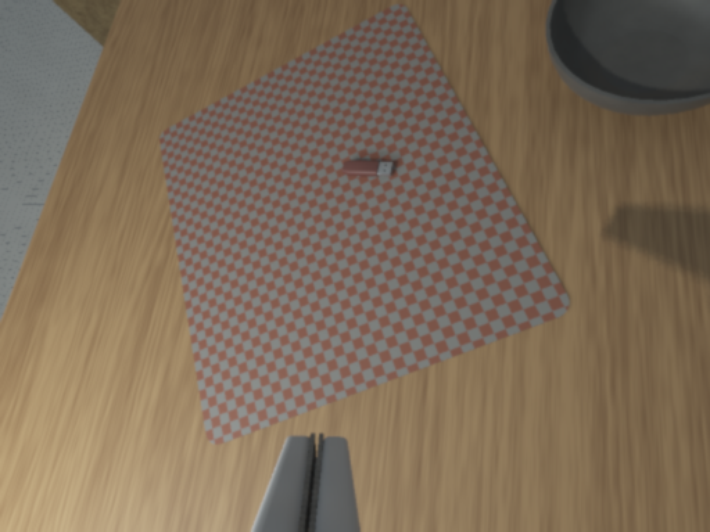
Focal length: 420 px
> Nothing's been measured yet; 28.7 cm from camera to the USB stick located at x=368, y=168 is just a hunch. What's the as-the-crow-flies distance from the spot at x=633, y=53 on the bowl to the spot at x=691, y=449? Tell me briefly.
Just about 29.1 cm.
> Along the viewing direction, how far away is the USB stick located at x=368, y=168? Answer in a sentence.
The camera is 36.8 cm from the USB stick located at x=368, y=168.
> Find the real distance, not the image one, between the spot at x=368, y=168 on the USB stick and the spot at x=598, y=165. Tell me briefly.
Around 18.1 cm, point to point.
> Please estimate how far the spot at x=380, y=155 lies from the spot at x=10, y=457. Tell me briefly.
Approximately 45.9 cm.
